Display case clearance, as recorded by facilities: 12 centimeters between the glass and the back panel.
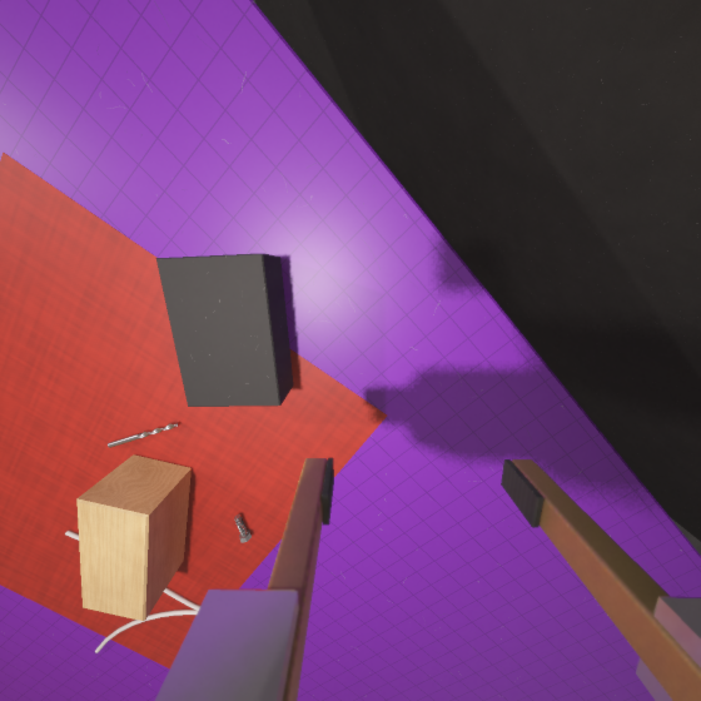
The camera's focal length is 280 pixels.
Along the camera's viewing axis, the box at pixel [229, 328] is 17 centimeters out.
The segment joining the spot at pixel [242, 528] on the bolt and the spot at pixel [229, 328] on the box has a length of 19 centimeters.
